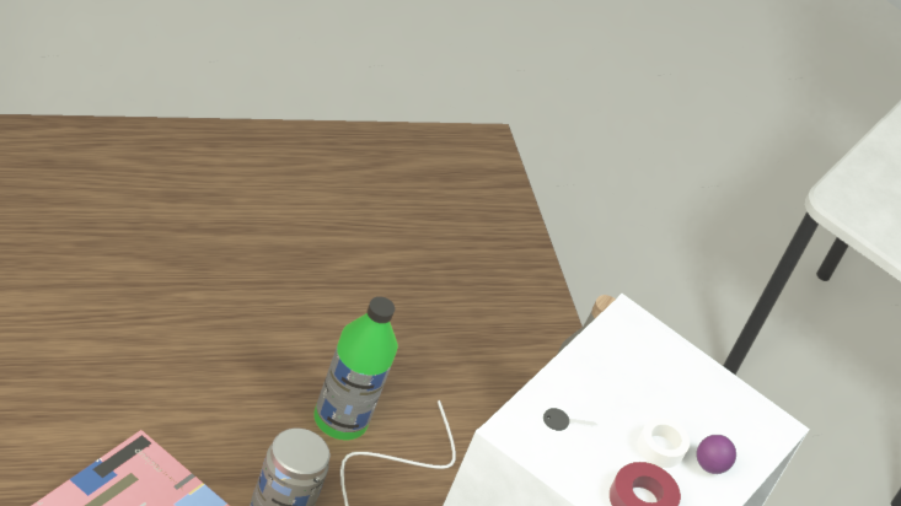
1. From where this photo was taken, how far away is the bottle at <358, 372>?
The scene depth at the bottle at <358, 372> is 2.74m.
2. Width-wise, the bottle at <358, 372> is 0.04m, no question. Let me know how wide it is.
In reality, the bottle at <358, 372> is 0.04m wide.
